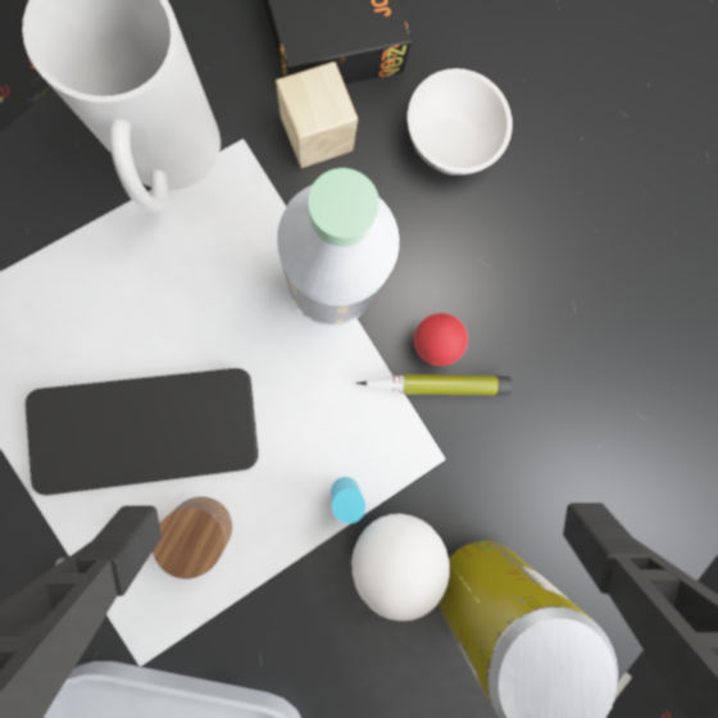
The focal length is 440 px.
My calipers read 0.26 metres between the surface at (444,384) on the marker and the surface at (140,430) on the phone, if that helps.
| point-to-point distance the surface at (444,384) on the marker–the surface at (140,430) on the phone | 0.26 metres |
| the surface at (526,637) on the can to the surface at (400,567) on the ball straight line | 0.089 metres |
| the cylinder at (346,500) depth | 0.342 metres |
